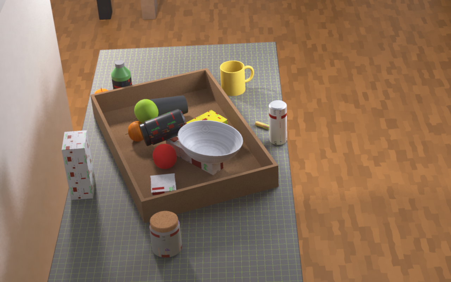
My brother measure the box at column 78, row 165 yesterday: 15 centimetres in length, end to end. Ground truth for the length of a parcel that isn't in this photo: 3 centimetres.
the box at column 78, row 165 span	15 centimetres.
